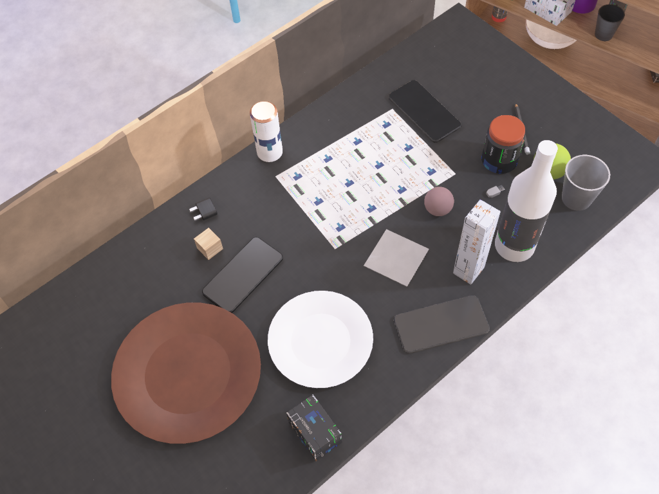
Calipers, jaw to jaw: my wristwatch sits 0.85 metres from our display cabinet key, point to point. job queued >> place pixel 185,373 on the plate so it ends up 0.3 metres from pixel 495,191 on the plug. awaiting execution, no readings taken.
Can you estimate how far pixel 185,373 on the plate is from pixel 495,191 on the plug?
0.69 metres
